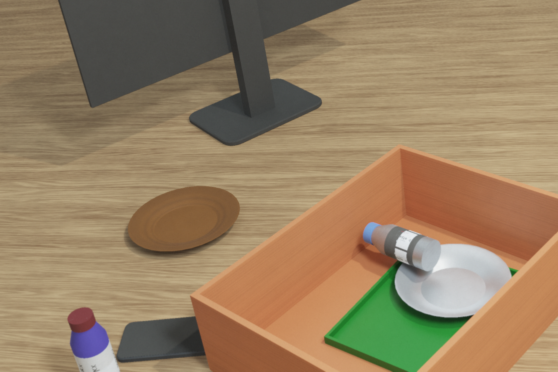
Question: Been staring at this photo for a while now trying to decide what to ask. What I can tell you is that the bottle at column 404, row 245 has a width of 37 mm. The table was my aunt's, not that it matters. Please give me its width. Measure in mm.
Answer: The physical width of the bottle at column 404, row 245 comes out to 37 mm.

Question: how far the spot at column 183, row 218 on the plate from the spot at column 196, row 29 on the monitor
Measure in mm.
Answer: Measured point to point, the spot at column 183, row 218 on the plate and the spot at column 196, row 29 on the monitor are 314 mm apart.

